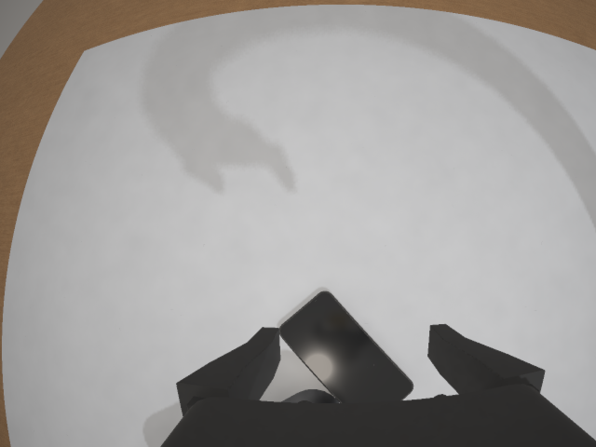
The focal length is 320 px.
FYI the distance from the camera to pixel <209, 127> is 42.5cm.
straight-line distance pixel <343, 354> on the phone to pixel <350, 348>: 1cm
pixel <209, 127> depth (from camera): 42.5cm
